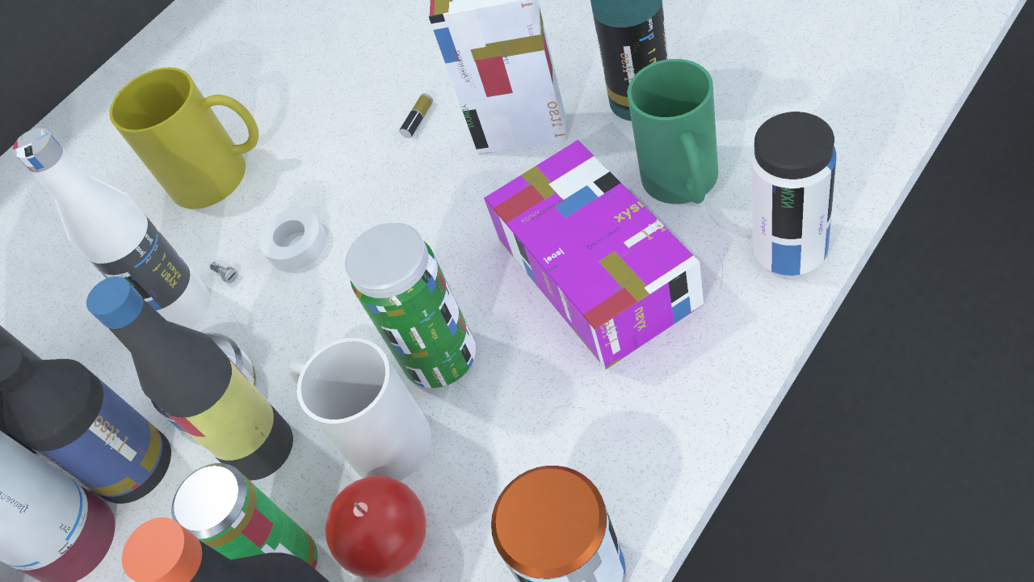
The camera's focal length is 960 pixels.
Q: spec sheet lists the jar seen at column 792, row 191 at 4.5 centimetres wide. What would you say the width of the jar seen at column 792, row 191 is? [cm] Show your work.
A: Physical span ≈ 4.5 cm (your figure)
Answer: 4.5 cm
